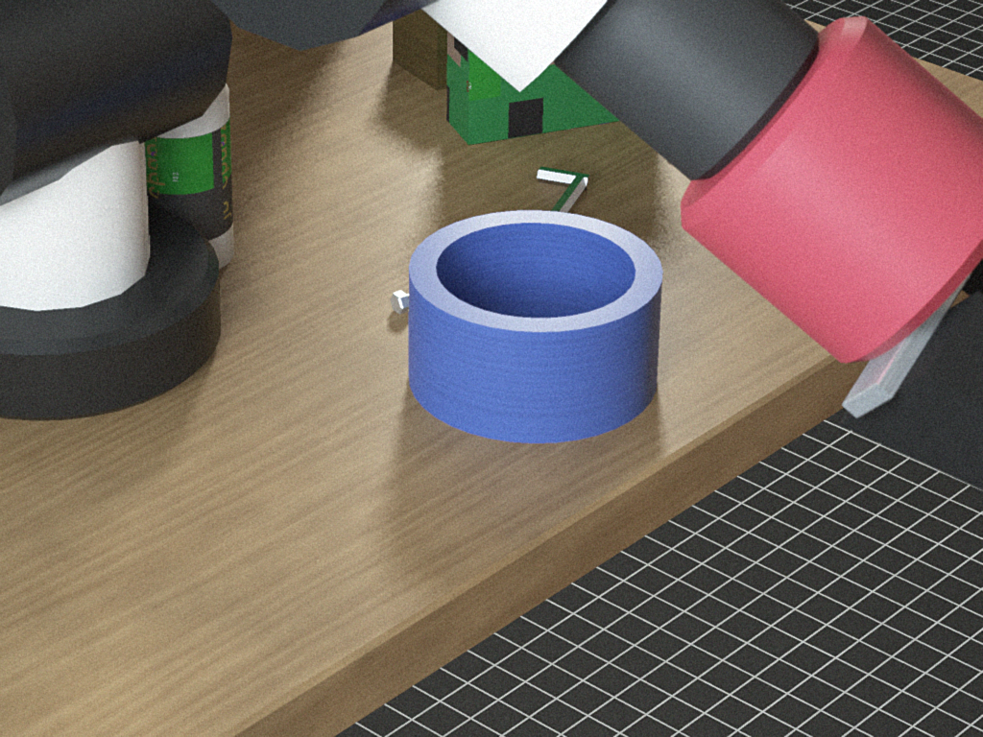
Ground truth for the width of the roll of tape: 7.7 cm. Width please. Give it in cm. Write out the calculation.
Real size ≈ 7.7 cm (given)
There's nothing to calculate: the width is 7.7 cm.
